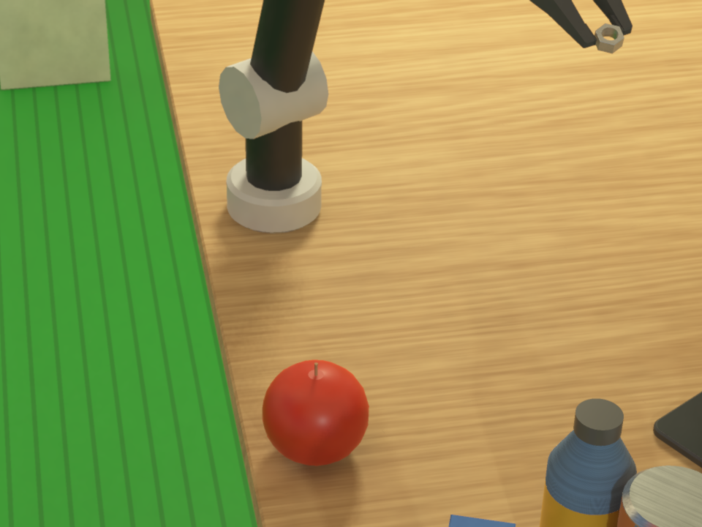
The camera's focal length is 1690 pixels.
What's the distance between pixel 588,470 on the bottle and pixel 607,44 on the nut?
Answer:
266 millimetres.
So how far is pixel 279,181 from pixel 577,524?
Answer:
485 millimetres.
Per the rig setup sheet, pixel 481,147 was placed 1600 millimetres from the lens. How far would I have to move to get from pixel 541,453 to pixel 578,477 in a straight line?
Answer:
184 millimetres.
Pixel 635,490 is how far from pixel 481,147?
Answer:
604 millimetres.
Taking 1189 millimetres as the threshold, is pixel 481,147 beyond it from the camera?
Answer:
Yep.
